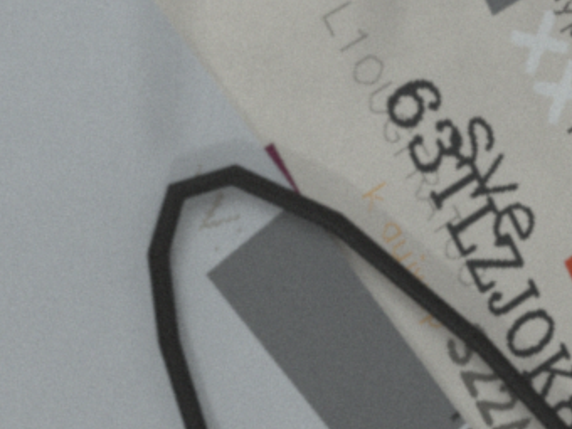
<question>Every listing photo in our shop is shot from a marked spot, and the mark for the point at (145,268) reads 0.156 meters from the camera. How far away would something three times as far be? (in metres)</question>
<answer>0.468 meters</answer>
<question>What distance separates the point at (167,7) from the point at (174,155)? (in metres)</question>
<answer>0.029 meters</answer>
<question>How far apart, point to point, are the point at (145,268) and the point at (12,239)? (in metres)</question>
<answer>0.026 meters</answer>
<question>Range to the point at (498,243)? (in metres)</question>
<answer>0.182 meters</answer>
